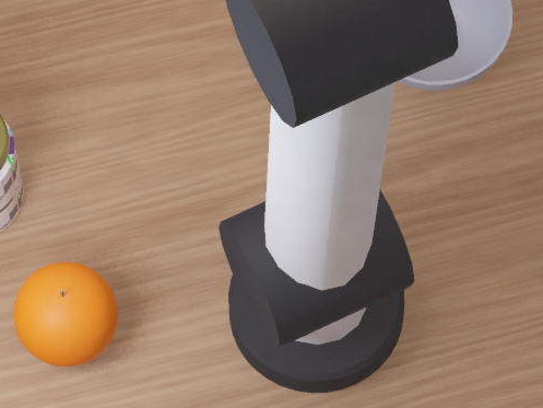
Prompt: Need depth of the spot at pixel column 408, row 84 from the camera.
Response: About 276cm

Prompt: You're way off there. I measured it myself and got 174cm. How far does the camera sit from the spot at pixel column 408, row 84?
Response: 174cm

